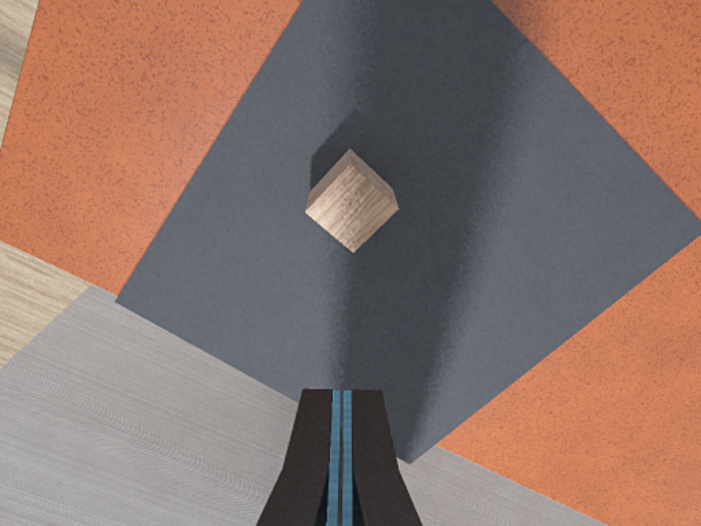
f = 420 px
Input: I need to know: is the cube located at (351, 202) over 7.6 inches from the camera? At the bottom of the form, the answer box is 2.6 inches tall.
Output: yes
